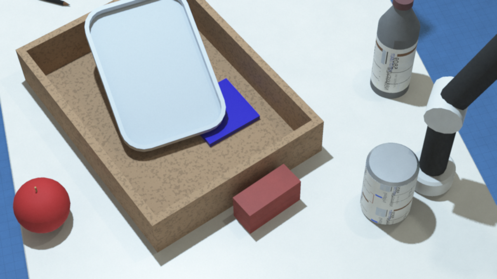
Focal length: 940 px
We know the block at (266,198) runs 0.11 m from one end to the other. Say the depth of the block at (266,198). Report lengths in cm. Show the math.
Physical size = 11.0 cm, as given
Edge pixels: (237, 218), (297, 177)
Size in pixels = √((297 − 237)² + (218 − 177)²) = 73 px
Depth = focal length × physical size ÷ size in pixels = 940 × 11.0 ÷ 73 = 141.6 cm
